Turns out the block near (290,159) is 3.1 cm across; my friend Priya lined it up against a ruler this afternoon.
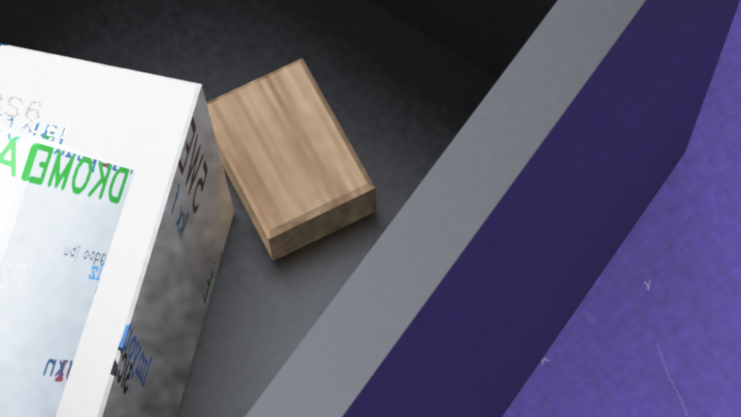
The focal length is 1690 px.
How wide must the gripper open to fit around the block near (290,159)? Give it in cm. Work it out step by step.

Actual span ~ 3.1 cm (from the question)
Answer: 3.1 cm
